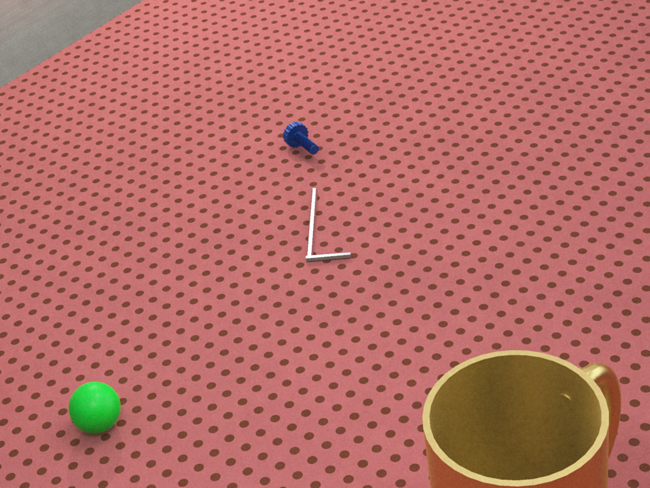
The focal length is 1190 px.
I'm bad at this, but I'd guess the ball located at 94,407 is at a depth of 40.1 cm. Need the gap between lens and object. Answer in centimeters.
67.1
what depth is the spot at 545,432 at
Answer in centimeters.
55.9
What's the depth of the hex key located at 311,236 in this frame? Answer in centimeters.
80.3
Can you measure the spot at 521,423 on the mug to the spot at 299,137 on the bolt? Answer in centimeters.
38.1
